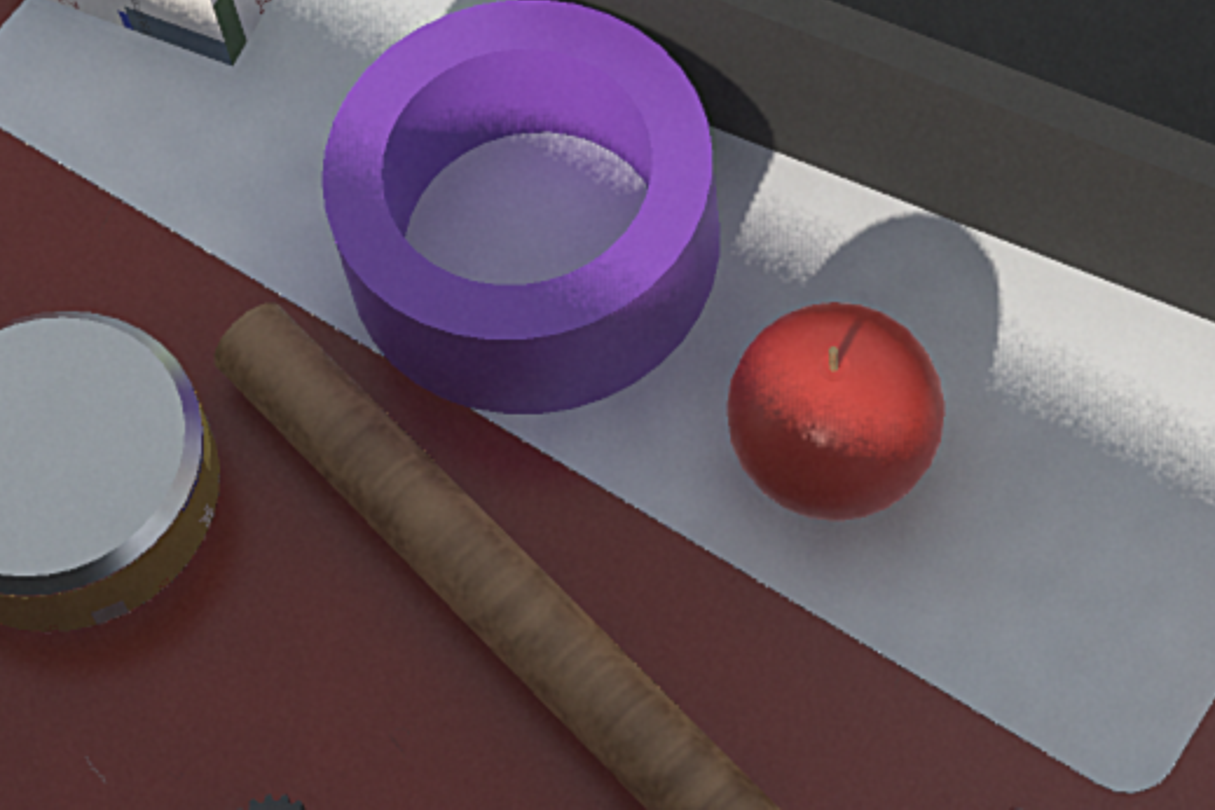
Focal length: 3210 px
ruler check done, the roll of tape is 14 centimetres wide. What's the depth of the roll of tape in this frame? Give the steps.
Actual span = 14.0 cm (as stated)
Opposite edges: (342, 265), (710, 147)
Apparent span = √((710 − 342)² + (265 − 147)²) = 386 px
Depth = focal length × actual span / apparent span = 3210 × 14.0 / 386 = 116.4 cm
